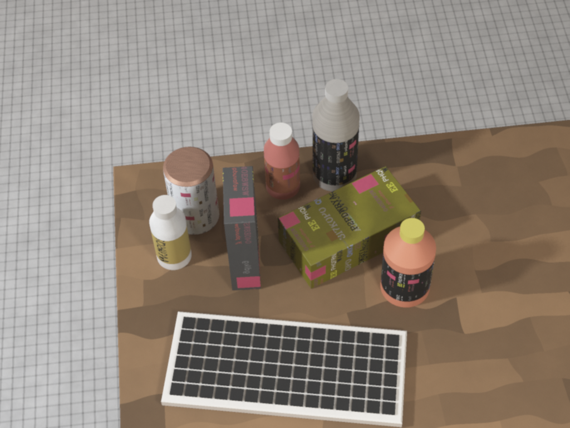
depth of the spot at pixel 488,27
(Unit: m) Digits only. 3.04
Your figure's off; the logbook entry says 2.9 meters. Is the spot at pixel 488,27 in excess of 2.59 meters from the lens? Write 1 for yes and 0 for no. 1
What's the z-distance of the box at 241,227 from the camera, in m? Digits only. 1.29
